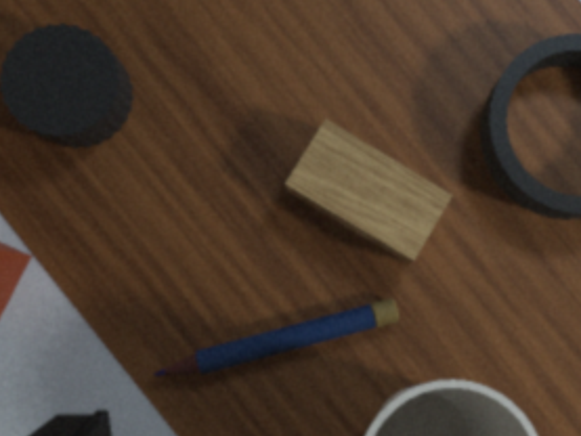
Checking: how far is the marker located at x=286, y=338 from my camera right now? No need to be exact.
14 inches
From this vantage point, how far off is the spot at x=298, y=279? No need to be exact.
14 inches
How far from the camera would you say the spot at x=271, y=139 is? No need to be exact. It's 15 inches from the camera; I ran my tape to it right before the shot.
15 inches
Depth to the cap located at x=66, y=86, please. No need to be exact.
14 inches
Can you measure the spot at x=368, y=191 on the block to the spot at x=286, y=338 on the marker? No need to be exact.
3 inches
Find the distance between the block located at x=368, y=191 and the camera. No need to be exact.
14 inches
